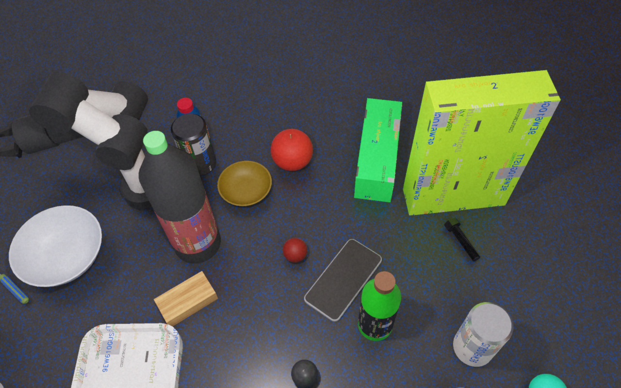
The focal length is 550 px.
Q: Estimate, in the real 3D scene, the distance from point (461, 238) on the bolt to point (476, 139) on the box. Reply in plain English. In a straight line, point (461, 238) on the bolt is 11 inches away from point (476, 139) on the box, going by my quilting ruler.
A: 11 inches, going by the figure you gave.
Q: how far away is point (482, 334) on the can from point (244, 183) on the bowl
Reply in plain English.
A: 27.3 inches
